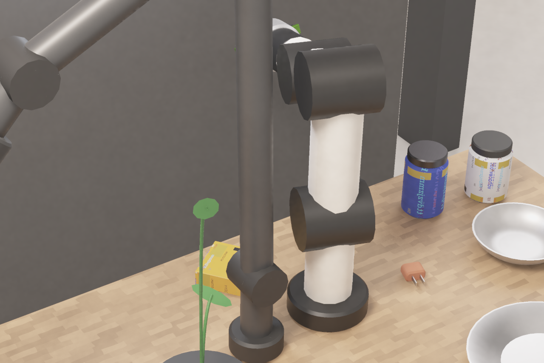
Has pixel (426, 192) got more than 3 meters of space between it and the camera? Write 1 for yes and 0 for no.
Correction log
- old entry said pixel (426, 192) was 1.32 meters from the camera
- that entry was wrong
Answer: 0
